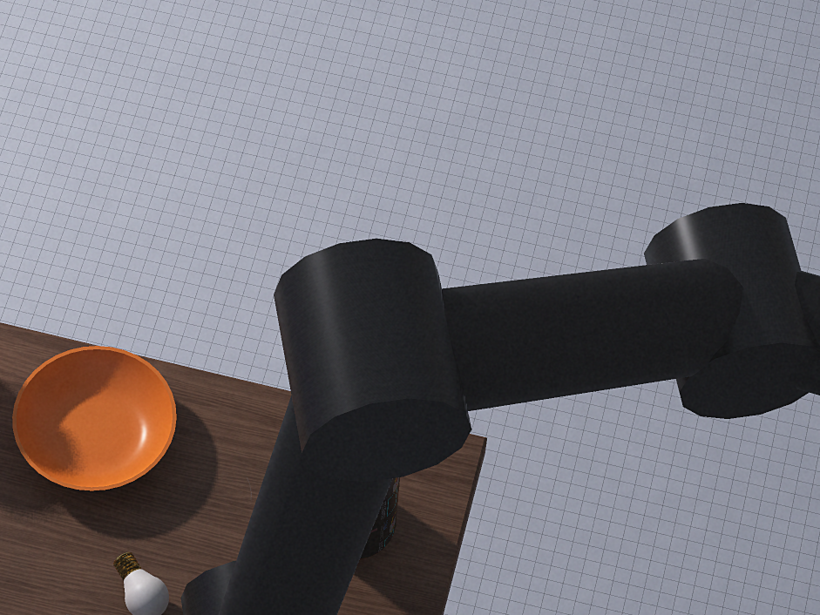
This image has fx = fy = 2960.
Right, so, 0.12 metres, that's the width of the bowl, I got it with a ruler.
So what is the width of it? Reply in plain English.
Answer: 0.12 metres wide.
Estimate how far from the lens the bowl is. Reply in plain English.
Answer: Depth: 2.21 metres.
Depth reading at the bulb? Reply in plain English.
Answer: That's 2.1 metres.
